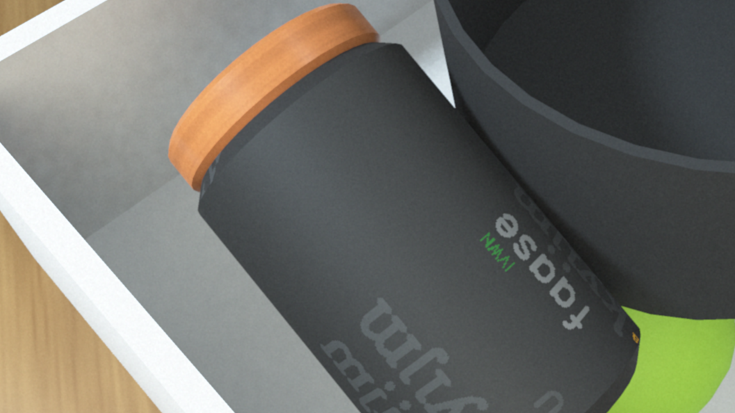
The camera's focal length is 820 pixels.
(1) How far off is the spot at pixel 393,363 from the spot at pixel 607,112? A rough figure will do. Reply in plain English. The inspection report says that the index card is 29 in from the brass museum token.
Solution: About 6 in.
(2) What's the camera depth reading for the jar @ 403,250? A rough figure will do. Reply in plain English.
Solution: 8 in from the camera.
